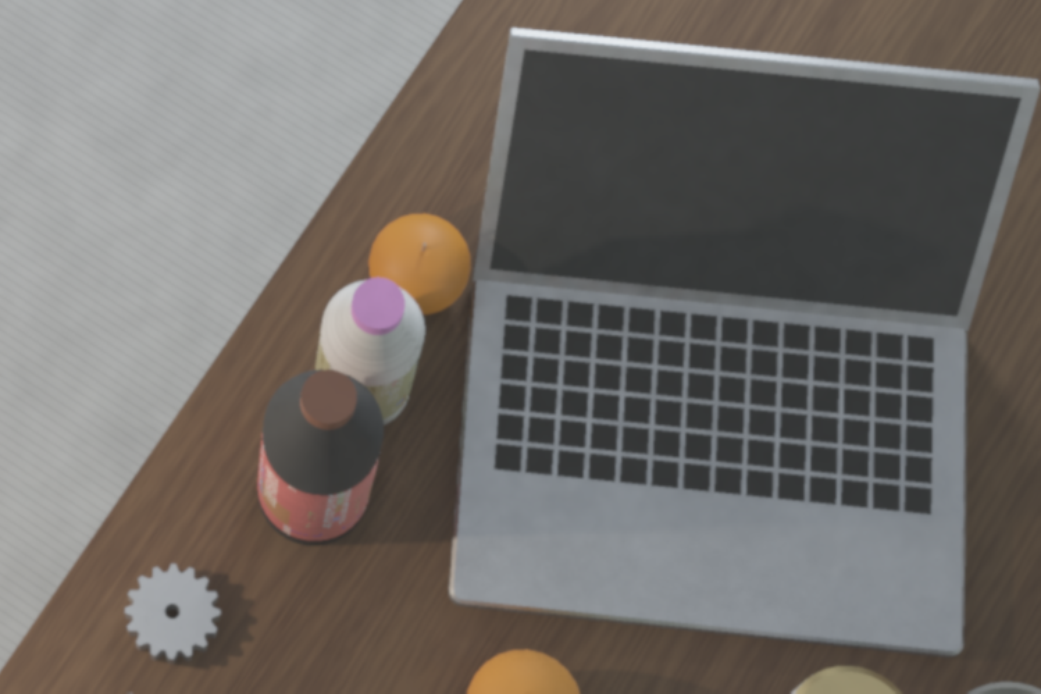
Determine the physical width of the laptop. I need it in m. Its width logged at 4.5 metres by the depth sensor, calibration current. 4.5 metres can't be right. It looks like about 0.3 metres.
